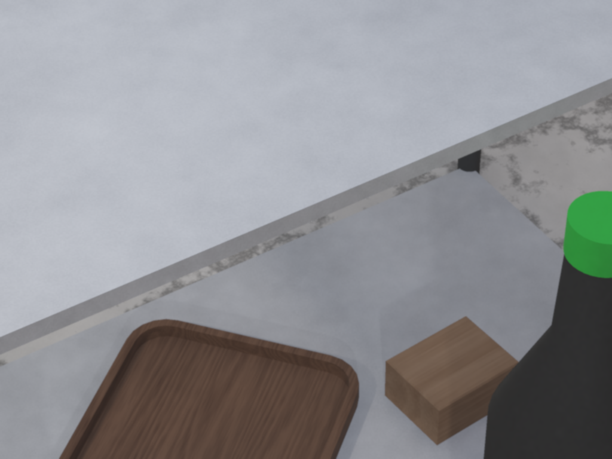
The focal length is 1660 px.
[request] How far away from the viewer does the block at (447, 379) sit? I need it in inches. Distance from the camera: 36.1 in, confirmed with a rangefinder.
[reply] 36.1 in
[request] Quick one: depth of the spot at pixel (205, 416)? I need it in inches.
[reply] about 36.8 in
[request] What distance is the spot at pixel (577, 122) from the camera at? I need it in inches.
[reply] about 45 in
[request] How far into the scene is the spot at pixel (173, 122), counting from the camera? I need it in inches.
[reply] about 25.3 in
